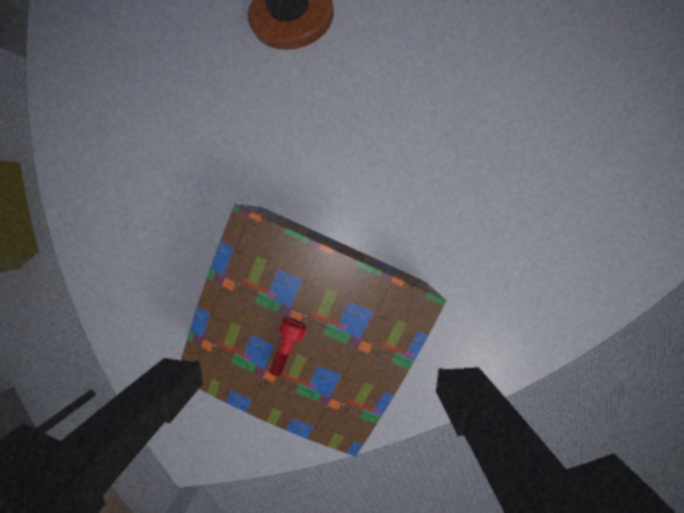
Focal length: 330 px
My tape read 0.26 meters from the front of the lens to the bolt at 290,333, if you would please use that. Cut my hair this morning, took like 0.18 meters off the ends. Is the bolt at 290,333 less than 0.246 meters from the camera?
No
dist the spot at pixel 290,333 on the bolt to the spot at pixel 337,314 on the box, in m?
Straight line: 0.044 meters.
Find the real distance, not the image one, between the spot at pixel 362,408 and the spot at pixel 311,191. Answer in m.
It comes to 0.227 meters.
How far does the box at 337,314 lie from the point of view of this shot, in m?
0.279 meters.
